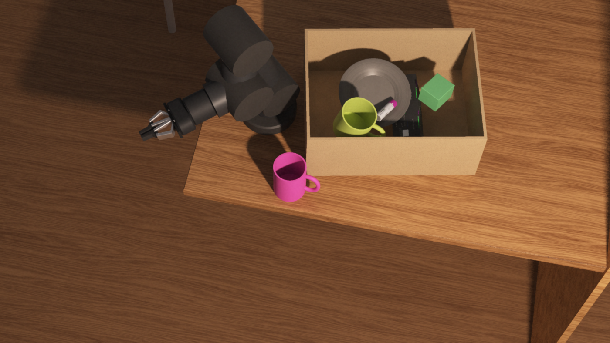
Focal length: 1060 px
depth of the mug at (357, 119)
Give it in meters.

about 2.43 meters

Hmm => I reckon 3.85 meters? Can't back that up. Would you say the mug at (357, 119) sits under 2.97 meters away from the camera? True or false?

true

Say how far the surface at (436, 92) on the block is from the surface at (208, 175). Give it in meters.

about 0.57 meters

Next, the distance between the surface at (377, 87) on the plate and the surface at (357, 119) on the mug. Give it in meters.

about 0.1 meters

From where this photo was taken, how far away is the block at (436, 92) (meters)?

about 2.44 meters

